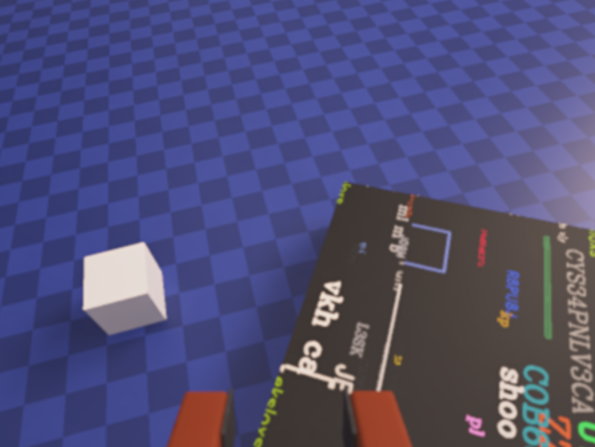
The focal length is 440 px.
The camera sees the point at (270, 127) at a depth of 314 mm.
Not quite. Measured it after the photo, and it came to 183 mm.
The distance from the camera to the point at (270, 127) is 183 mm.
